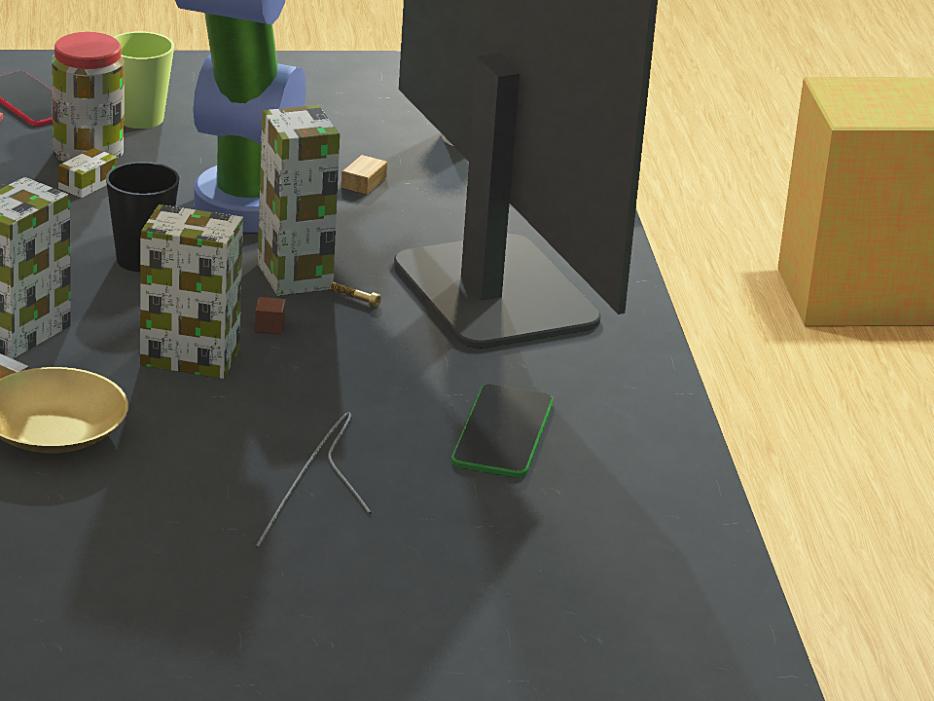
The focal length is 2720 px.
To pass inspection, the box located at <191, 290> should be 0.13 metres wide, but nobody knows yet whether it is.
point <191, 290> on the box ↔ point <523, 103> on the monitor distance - 0.41 metres.
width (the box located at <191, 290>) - 0.1 metres.
